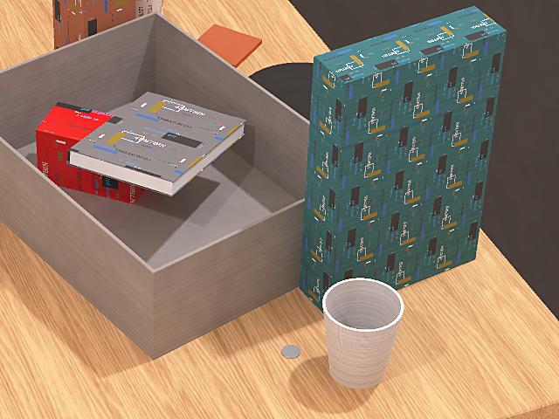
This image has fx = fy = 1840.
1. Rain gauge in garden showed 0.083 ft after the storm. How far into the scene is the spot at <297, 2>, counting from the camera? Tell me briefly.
Somewhere near 10.9 ft.
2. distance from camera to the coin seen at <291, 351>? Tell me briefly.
That's 6.4 ft.
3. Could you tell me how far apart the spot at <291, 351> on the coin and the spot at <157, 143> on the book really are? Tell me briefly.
Approximately 0.9 ft.
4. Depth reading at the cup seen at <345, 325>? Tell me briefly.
I'd say 6.4 ft.
